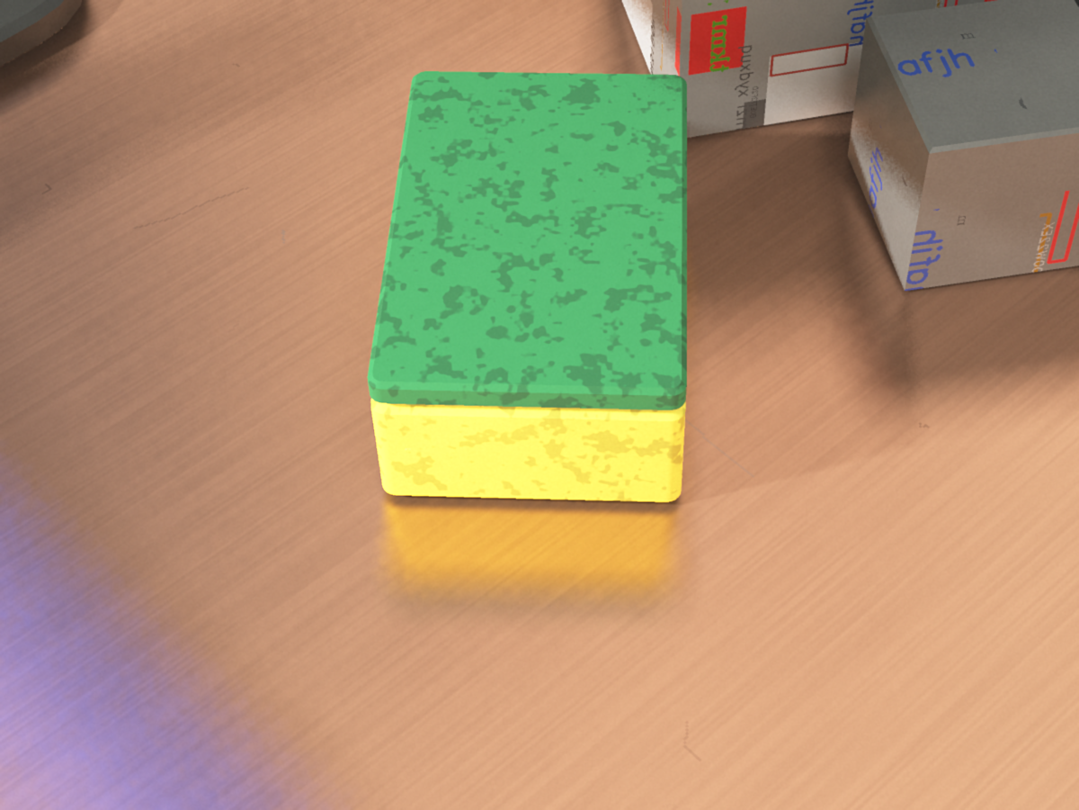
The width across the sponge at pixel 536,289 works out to 6 centimetres.
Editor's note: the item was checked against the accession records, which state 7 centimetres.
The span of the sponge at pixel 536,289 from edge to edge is 7 centimetres.
